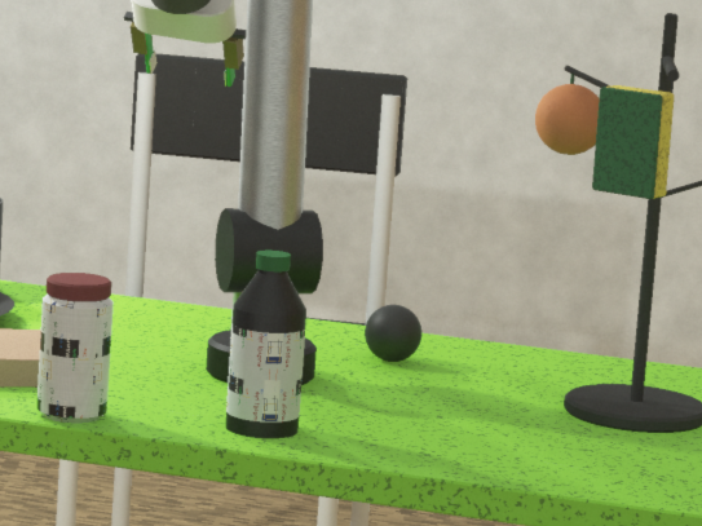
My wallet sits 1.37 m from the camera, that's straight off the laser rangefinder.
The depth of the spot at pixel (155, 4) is 2.91 m.
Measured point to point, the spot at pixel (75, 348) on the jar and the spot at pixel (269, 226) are 0.27 m apart.
